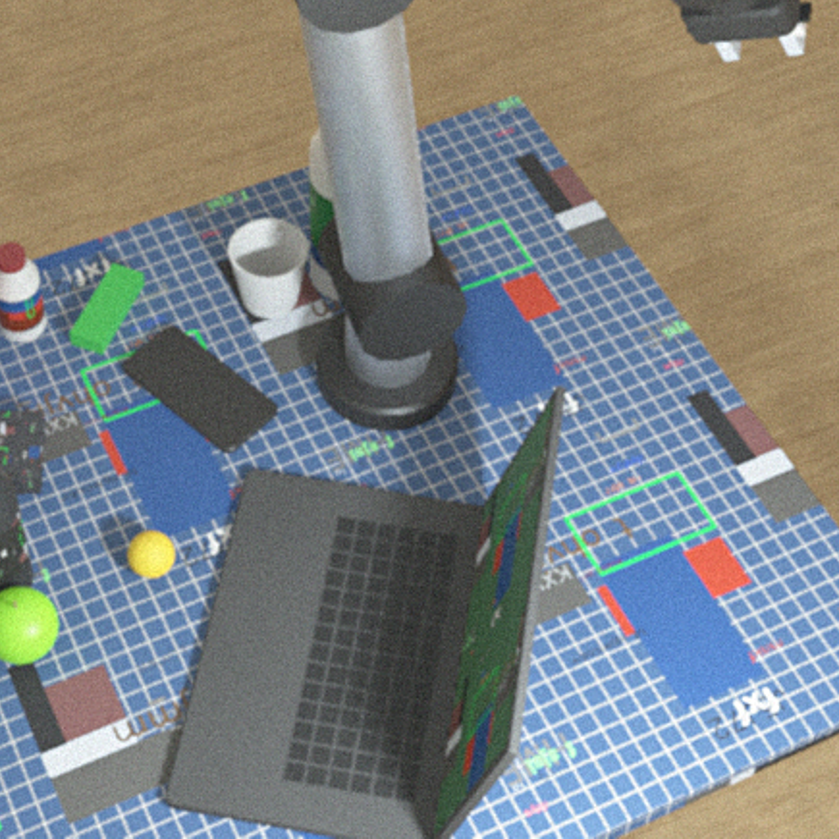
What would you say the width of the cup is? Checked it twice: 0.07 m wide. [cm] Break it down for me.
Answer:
Real size ~ 7.0 cm (your figure)
Answer: 7.0 cm
